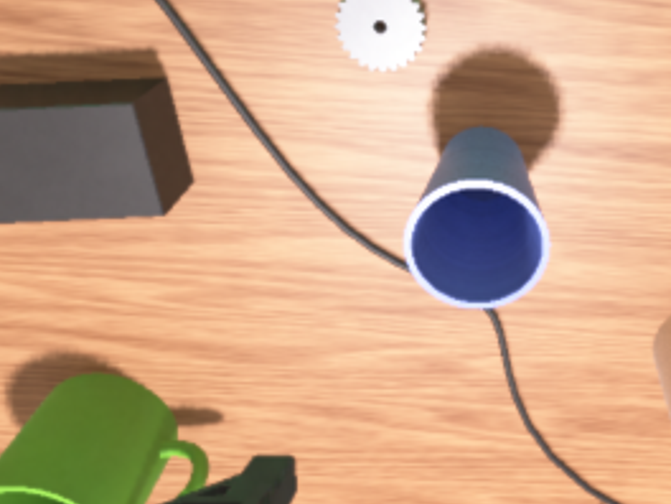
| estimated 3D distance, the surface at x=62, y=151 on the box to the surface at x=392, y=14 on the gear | 18 centimetres |
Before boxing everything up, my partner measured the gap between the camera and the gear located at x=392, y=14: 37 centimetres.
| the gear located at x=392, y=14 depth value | 37 centimetres |
